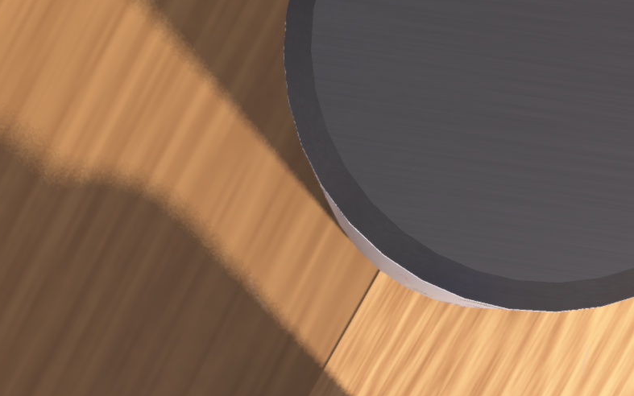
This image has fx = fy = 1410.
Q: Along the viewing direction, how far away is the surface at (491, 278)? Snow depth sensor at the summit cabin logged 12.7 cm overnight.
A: Its depth is about 19.2 cm.
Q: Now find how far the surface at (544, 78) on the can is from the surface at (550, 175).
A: Straight line: 1.3 cm.
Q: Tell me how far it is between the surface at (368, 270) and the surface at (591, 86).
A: About 11.7 cm apart.
